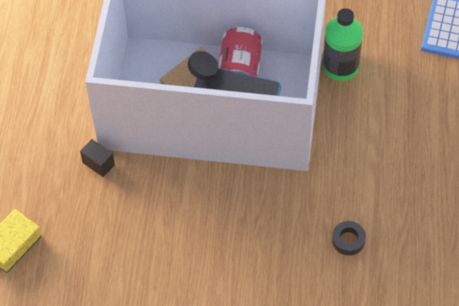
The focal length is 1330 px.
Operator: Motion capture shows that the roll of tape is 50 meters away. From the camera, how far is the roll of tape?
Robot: I think there's been a mix-up: it looks like 2.3 meters, not 50 meters.
